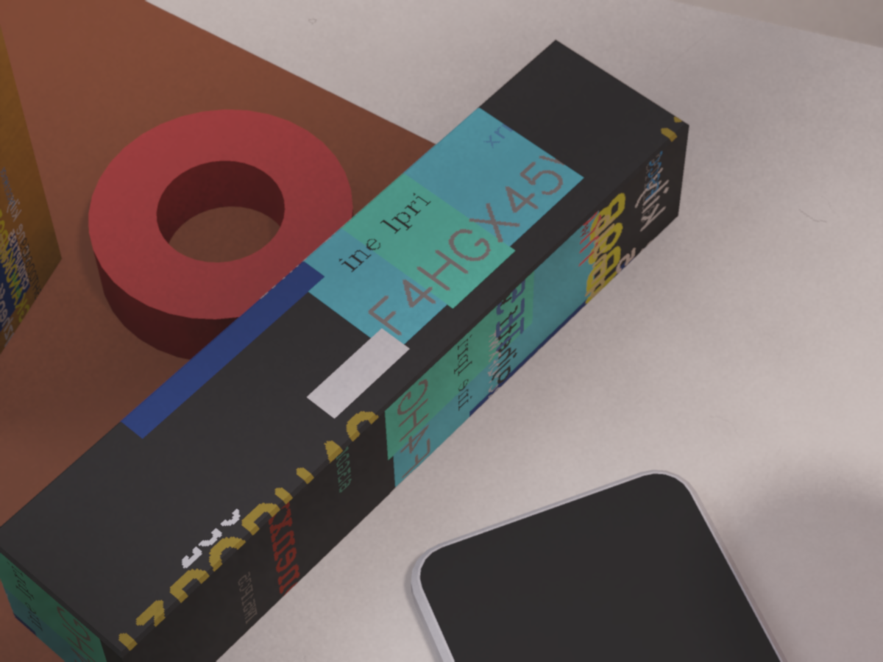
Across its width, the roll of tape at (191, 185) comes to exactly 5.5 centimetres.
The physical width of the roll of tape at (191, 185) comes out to 5.5 centimetres.
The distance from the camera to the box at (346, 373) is 41 centimetres.
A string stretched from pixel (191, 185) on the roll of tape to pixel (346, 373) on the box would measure 7.4 centimetres.
